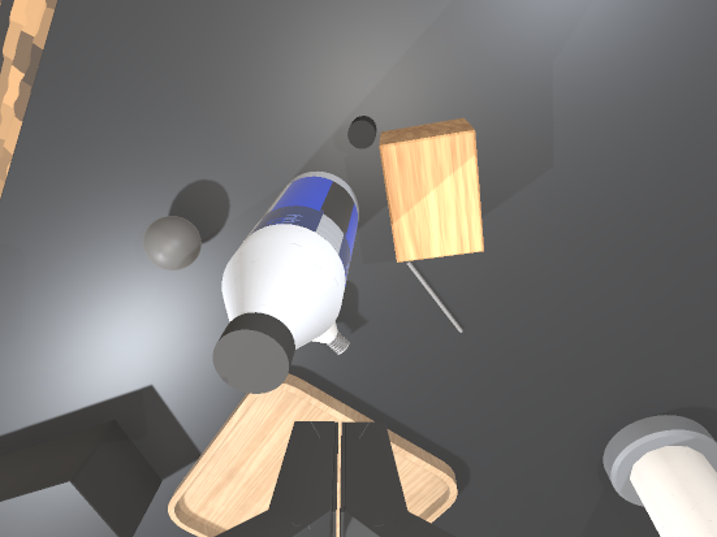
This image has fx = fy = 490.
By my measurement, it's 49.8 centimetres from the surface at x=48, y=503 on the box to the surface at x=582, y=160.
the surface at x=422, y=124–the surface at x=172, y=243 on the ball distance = 19 centimetres
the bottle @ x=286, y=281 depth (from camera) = 21.1 centimetres
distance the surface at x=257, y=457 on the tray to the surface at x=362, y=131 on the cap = 32.2 centimetres
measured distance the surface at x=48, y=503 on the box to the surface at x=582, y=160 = 49.8 centimetres
